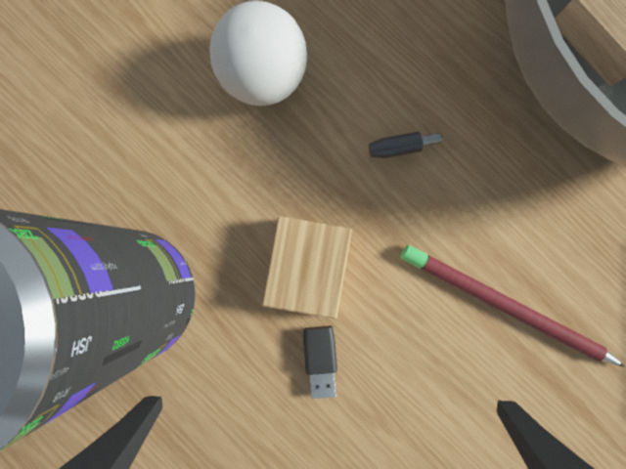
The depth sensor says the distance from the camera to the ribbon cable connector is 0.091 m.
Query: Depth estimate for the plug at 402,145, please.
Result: Close to 0.21 m.
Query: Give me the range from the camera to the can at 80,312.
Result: About 0.111 m from the camera.
